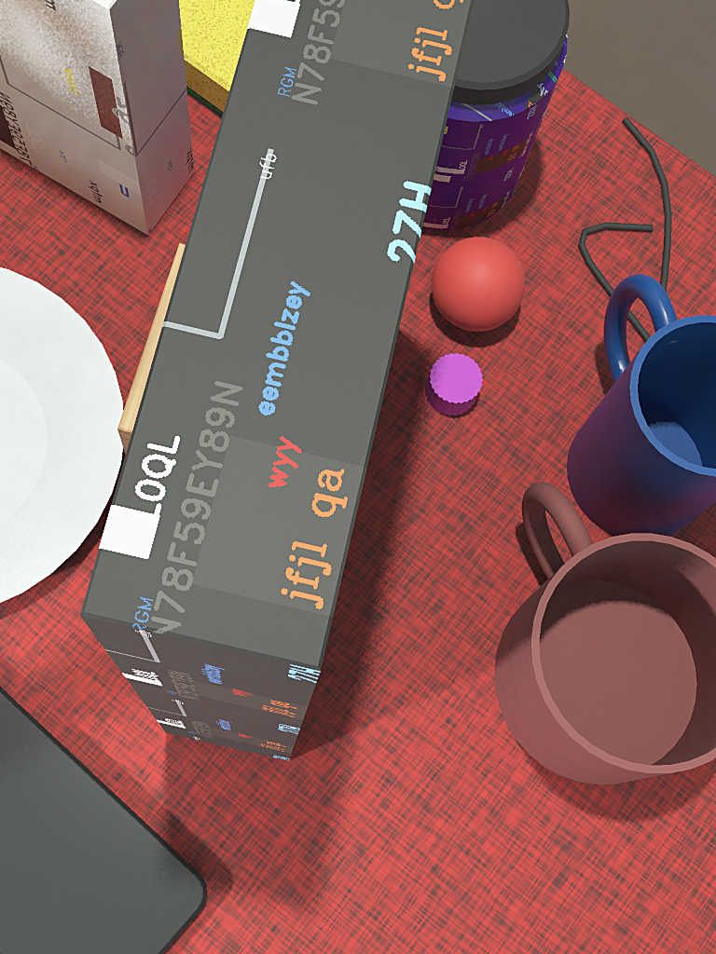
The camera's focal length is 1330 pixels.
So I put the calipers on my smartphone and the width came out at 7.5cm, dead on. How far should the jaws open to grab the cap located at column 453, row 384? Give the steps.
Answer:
Depth ≈ 59.7 cm
Edge pixels: (429, 374), (477, 394)
Size in pixels = √((477 - 429)² + (394 - 374)²) = 52 px
Real size = depth · size in pixels / focal length = 59.7 · 52 / 1330 = 2.3 cm
